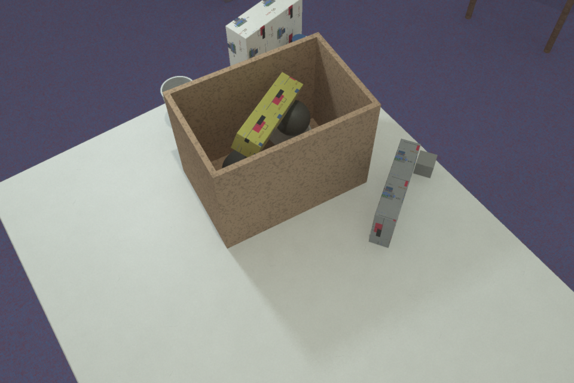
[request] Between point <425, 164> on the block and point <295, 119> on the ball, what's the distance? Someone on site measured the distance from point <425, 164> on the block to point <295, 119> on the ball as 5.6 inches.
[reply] 5.6 inches.
